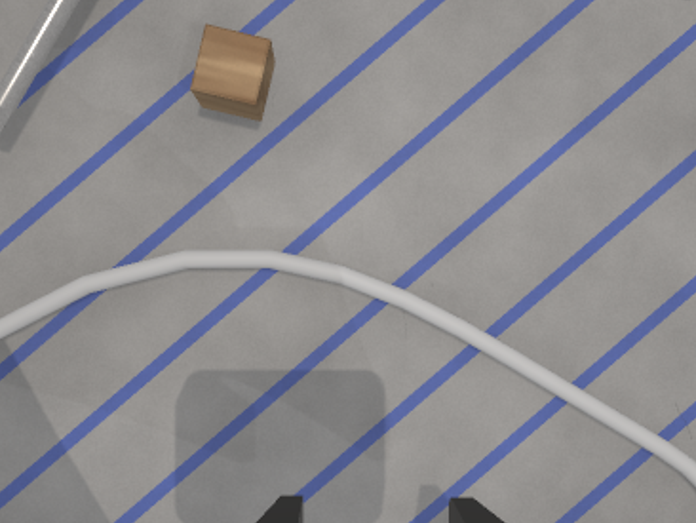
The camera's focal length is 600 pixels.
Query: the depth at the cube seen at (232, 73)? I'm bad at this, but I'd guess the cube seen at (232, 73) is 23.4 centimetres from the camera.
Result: approx. 18.2 centimetres
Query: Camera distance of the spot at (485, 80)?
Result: approx. 20.7 centimetres
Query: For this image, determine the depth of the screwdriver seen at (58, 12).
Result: approx. 18.6 centimetres
